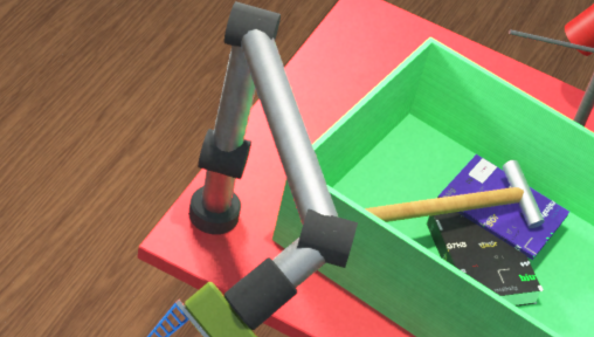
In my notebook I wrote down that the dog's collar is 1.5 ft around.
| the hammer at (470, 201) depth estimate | 6.9 ft |
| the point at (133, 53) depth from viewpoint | 10.8 ft |
